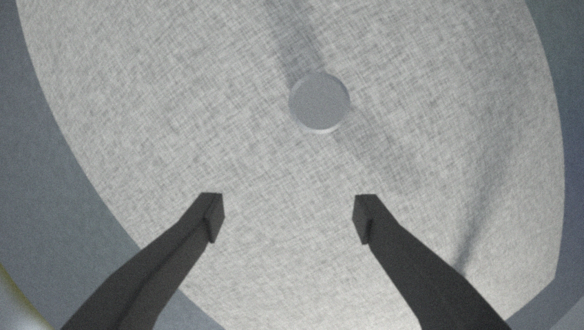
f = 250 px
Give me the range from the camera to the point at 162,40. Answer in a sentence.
The point at 162,40 sits 307 mm from the camera.
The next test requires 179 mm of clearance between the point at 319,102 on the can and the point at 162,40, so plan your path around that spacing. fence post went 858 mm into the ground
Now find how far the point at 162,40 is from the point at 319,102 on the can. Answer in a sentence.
From the point at 319,102 on the can to the point at 162,40 it is 273 mm.
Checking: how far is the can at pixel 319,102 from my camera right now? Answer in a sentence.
The can at pixel 319,102 has a depth from the camera of 202 mm.
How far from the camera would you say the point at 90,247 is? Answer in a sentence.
Relative to the camera, the point at 90,247 sits at a depth of 1230 mm.
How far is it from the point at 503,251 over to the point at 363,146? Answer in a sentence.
Between the point at 503,251 and the point at 363,146, the distance is 450 mm.
